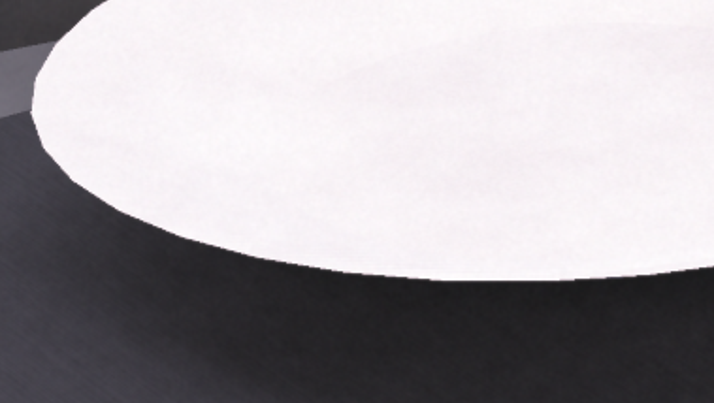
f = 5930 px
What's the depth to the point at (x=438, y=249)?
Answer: 1.38 metres.
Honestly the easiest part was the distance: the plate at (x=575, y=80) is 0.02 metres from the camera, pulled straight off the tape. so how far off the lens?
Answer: I think there's been a mix-up: it looks like 1.48 metres, not 0.02 metres.
